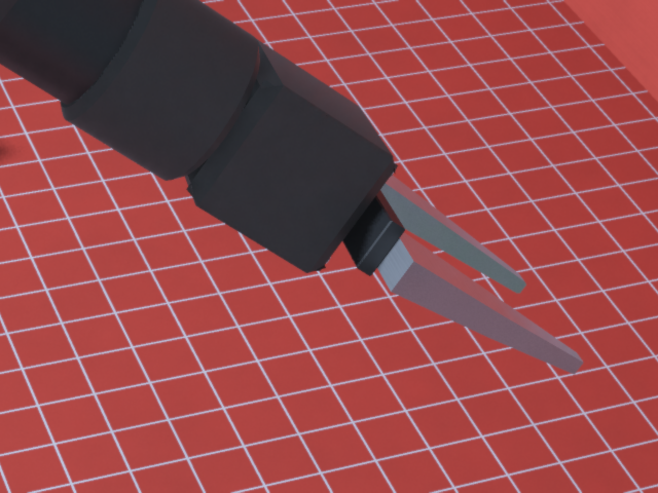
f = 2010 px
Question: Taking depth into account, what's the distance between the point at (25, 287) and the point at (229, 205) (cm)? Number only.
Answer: 39

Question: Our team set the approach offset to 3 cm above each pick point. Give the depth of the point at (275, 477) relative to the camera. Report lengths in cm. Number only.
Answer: 89.8

